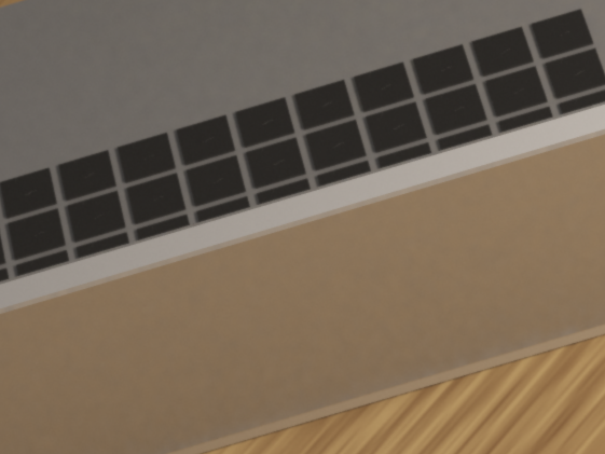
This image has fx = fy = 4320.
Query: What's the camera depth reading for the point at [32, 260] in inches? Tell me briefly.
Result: Somewhere near 51.4 inches.
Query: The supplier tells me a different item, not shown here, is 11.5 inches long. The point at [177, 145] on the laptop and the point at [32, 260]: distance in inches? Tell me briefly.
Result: They're about 2.4 inches apart.
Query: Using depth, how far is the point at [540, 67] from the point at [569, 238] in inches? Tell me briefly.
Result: I'd say 7.1 inches.
